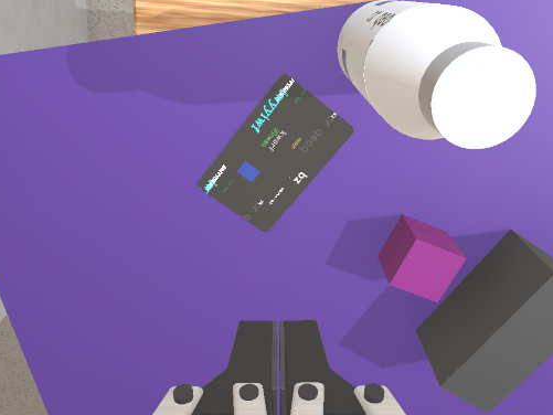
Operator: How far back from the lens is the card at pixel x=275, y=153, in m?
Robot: About 0.289 metres
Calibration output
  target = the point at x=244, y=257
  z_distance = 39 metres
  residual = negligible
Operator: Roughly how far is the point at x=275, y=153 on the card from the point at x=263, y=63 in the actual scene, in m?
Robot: About 0.053 metres
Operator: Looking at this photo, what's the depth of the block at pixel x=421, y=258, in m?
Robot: About 0.283 metres
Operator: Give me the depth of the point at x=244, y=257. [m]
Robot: Roughly 0.319 metres. The 39 metres figure must have the wrong number or unit.
